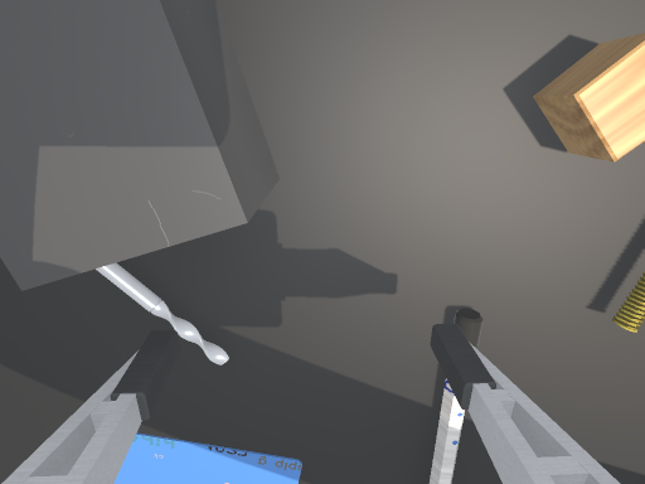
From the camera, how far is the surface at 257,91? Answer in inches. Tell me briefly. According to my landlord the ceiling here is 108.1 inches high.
Approximately 4.6 inches.
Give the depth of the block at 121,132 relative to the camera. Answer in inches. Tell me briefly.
It's 2.9 inches away.
